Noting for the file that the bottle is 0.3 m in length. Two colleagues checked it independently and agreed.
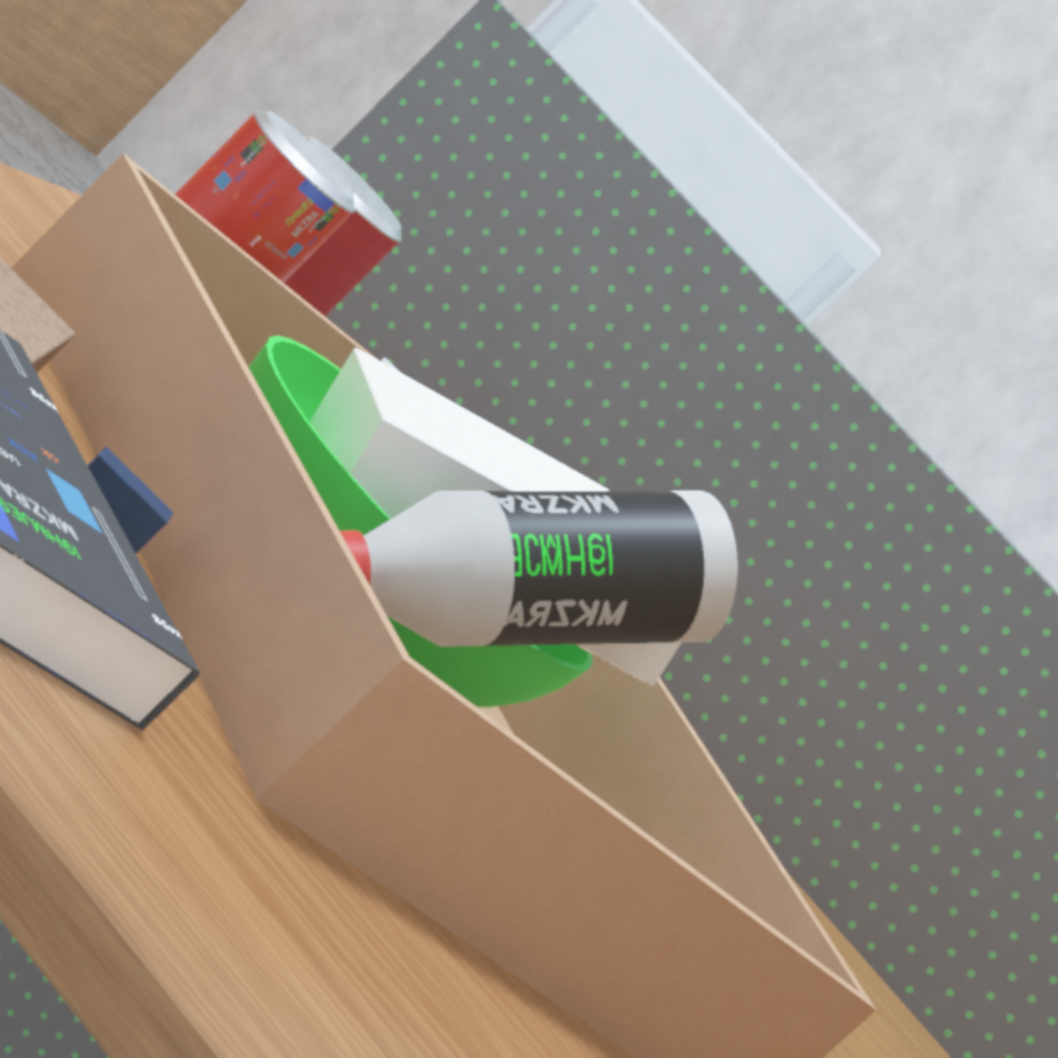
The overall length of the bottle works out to 0.3 m.
